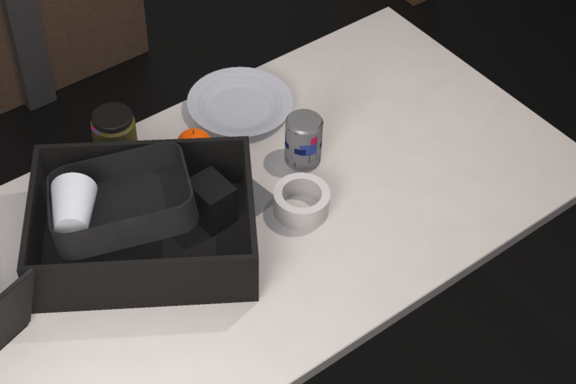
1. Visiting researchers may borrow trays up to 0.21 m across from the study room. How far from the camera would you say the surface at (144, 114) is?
3.22 m
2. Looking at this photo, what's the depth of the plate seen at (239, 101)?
2.03 m
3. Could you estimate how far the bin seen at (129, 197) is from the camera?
1.72 m
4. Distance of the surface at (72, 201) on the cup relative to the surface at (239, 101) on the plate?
0.54 m
